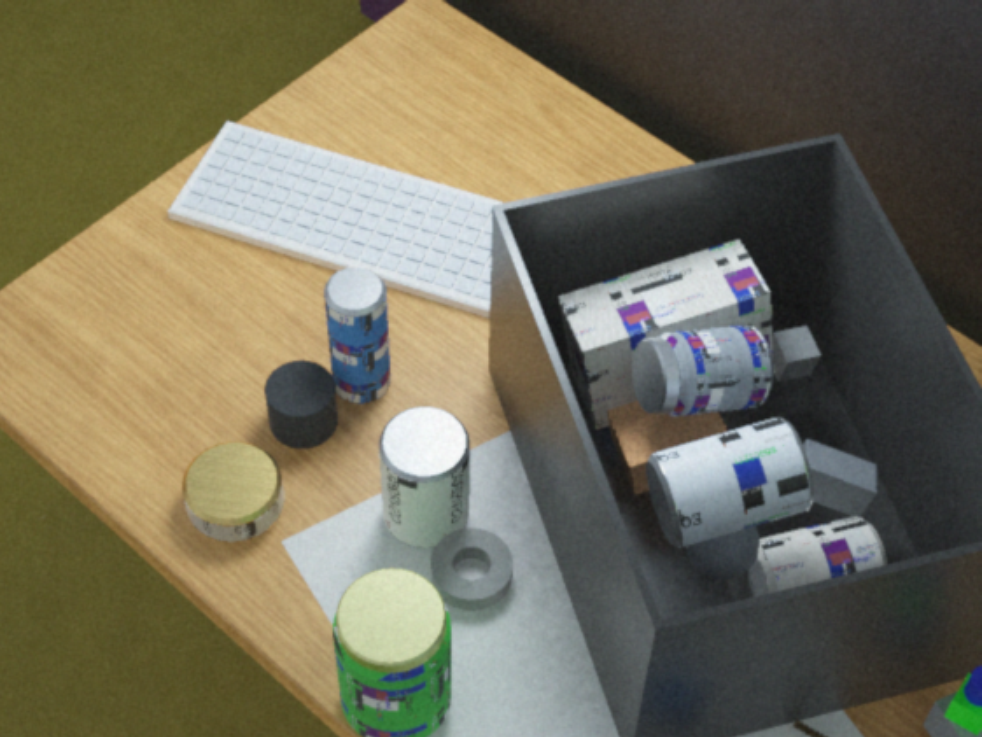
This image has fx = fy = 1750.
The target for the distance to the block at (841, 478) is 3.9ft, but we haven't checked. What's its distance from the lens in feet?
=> 4.6ft.
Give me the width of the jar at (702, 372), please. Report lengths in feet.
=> 0.2ft wide.
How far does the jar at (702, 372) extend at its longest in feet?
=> About 0.4ft.
